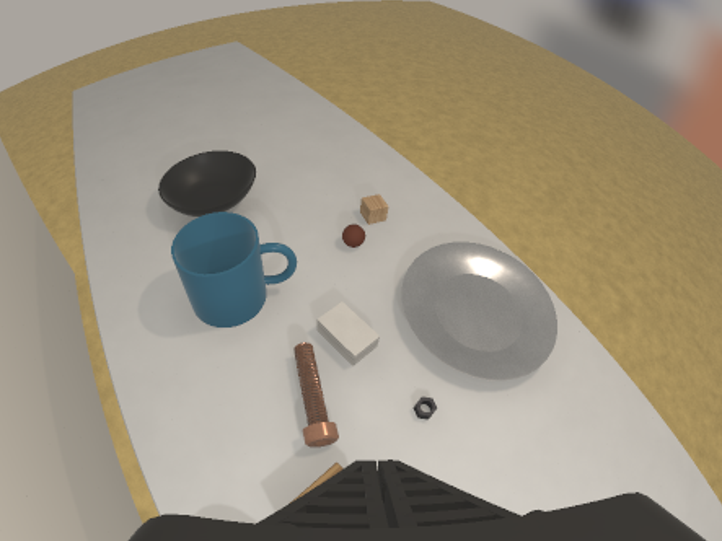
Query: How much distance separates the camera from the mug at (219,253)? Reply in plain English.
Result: The mug at (219,253) is at a depth of 44cm.
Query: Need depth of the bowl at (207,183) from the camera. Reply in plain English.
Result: In camera coordinates, the bowl at (207,183) has a depth of 56cm.
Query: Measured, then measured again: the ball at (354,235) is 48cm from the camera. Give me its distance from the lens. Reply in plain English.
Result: The camera depth at the ball at (354,235) is 48cm.
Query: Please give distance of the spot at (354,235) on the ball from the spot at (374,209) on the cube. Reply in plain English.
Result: The spot at (354,235) on the ball and the spot at (374,209) on the cube are 6cm apart.
